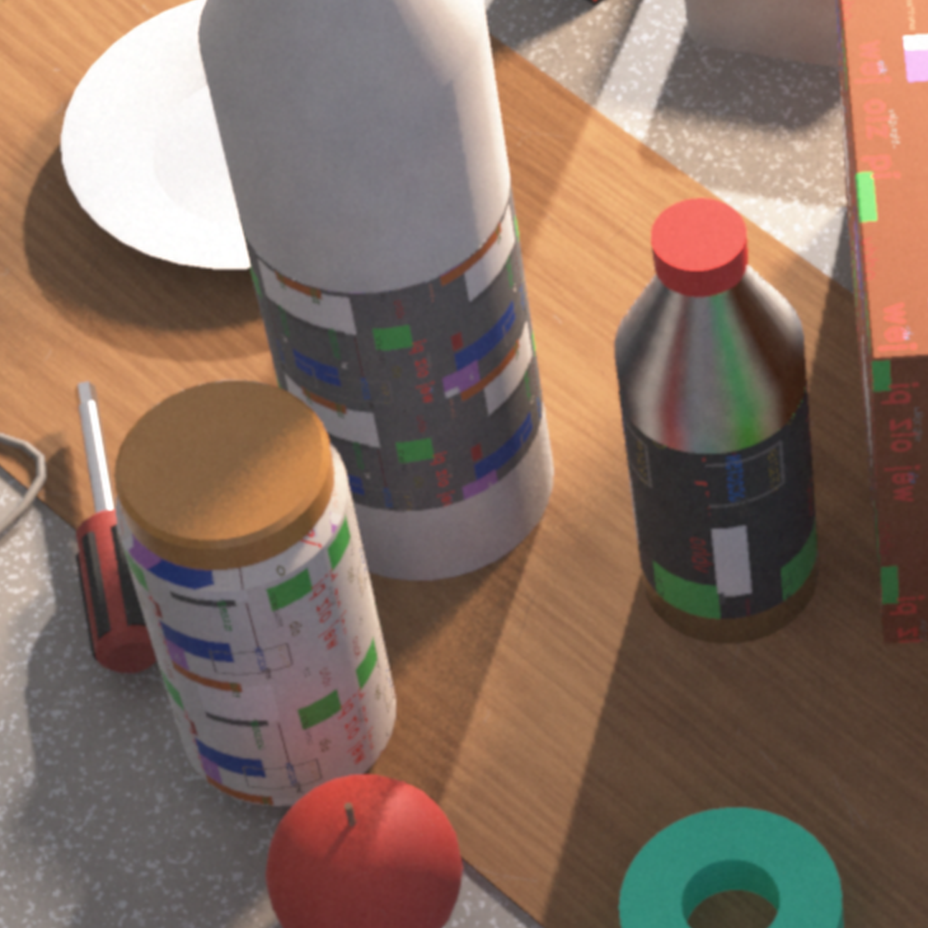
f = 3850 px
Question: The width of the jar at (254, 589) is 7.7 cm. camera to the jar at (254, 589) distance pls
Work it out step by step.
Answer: True size = 7.7 cm (given)
Opposite edges: (146, 624), (362, 558)
Apparent size = sqrt((362 - 146)**2 + (624 - 558)**2) = 226 px
Distance from the camera = focal length * true size / apparent size = 3850 * 7.7 / 226 = 131.2 cm
